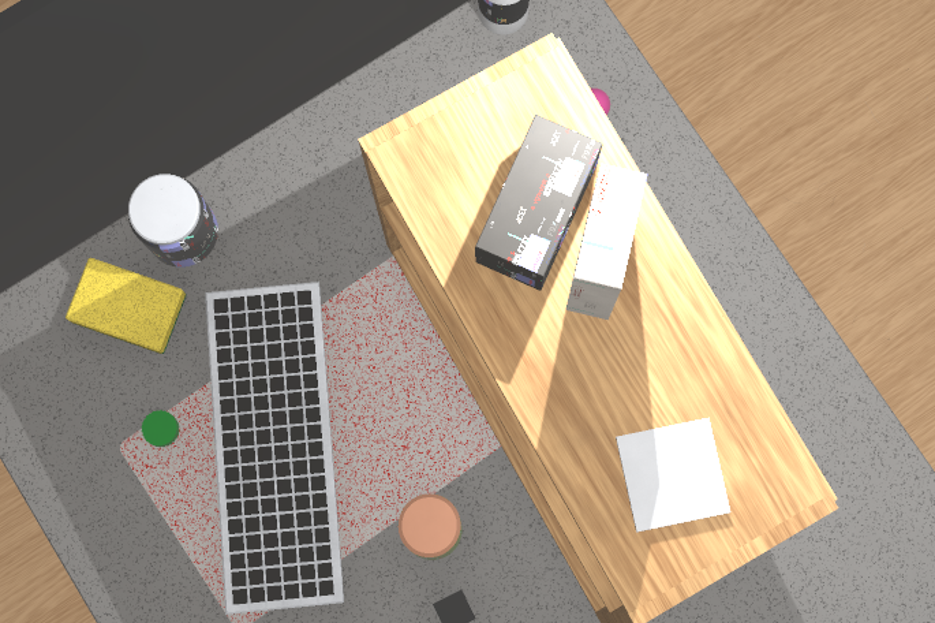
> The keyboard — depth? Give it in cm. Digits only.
215
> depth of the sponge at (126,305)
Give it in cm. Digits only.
217
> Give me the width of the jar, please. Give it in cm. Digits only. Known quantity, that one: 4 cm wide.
4
